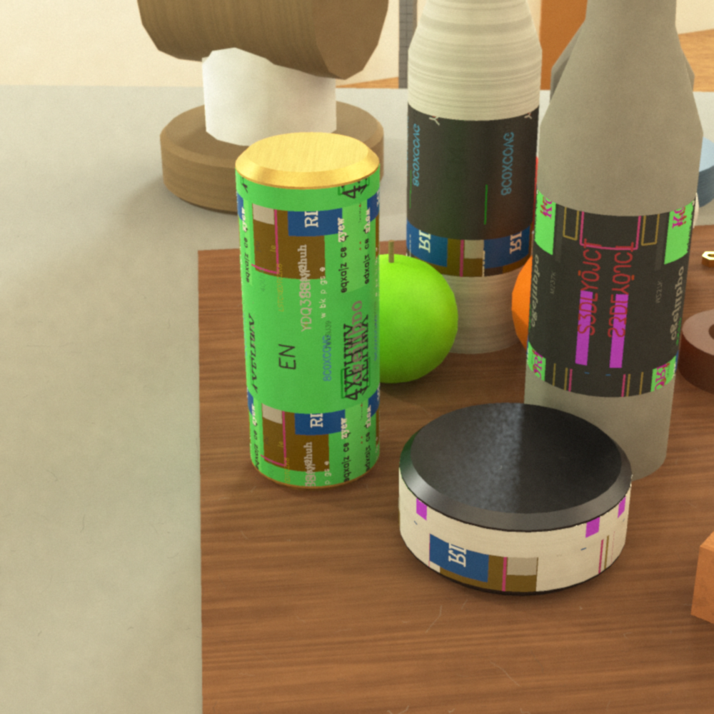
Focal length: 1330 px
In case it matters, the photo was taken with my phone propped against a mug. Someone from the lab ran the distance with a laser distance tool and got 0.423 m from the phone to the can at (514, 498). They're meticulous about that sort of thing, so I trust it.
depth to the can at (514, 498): 0.423 m.
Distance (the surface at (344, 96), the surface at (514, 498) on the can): 0.559 m.
